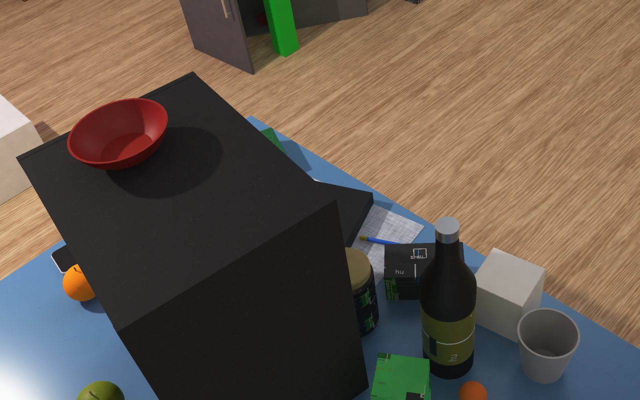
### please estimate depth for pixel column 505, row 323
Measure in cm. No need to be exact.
100cm

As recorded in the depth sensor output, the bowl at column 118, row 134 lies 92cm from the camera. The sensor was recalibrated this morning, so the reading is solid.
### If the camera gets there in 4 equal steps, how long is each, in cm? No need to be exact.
23cm

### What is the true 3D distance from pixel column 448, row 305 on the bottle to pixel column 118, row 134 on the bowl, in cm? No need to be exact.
52cm

